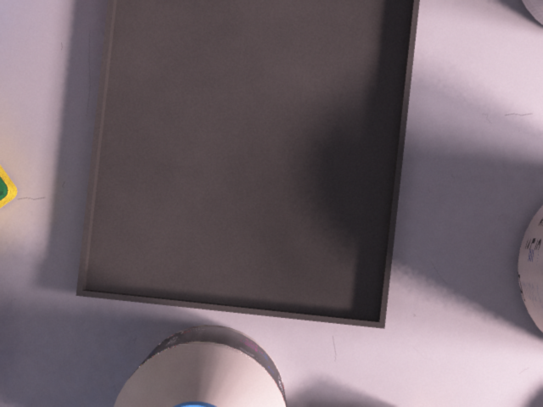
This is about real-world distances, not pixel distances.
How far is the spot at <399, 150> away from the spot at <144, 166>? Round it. ~4 in.
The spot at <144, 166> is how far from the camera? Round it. ~30 in.
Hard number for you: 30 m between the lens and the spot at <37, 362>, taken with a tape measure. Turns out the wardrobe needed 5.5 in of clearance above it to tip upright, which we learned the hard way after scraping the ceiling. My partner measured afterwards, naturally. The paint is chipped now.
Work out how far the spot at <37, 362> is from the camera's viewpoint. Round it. It looks closer to 30 in, so I'd double-check that 30 m.
